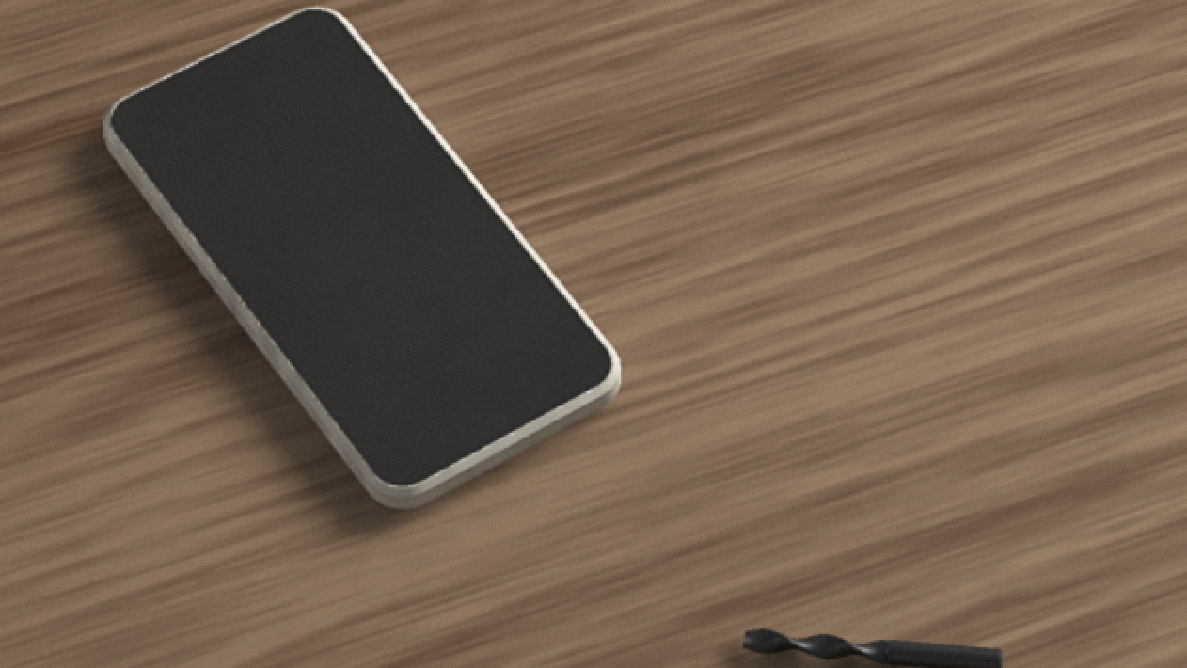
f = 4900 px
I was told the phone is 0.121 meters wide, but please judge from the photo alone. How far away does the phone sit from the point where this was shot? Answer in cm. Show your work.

Real size ≈ 7.0 cm
Endpoints: (250, 337), (467, 172)
Size in the image = √((467 - 250)² + (337 - 172)²) = 273 px
Distance from the camera = focal length · real size / size in the image = 4900 · 7.0 / 273 = 125.6 cm
